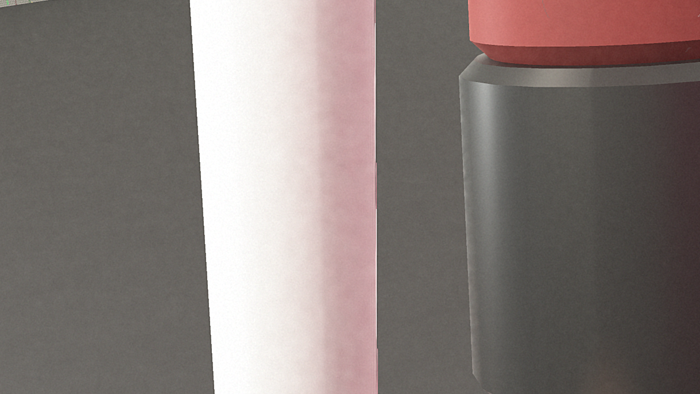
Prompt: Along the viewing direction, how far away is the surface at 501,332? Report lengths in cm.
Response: 19.9 centimetres

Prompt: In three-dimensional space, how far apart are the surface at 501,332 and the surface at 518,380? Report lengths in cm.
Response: 0.8 centimetres

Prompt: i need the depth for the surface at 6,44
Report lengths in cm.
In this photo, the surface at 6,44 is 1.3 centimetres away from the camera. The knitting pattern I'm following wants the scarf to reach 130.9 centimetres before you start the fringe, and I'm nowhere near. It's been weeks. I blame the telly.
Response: Roughly 383 centimetres. The 1.3 centimetres figure must have the wrong number or unit.

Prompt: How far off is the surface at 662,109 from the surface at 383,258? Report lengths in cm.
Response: 127.3 centimetres

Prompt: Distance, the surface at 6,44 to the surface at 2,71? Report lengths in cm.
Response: 62.9 centimetres

